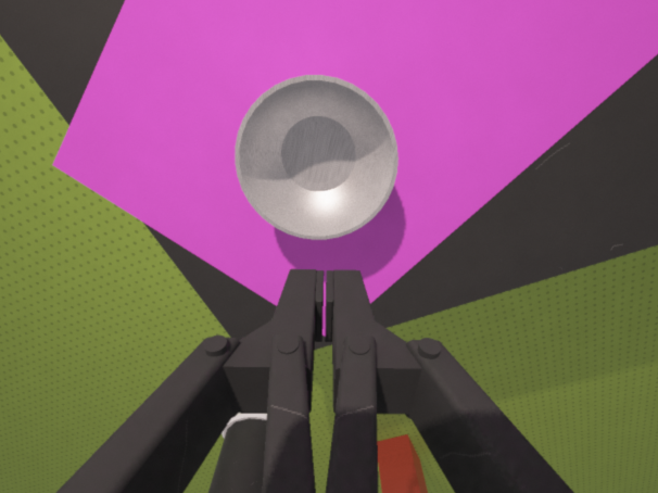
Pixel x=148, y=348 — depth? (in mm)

About 1473 mm.

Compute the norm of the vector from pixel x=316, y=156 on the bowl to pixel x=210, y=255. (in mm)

143 mm

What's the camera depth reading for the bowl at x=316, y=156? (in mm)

It's roughly 253 mm from the lens.

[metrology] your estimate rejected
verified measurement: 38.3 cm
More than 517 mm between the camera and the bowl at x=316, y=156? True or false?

false

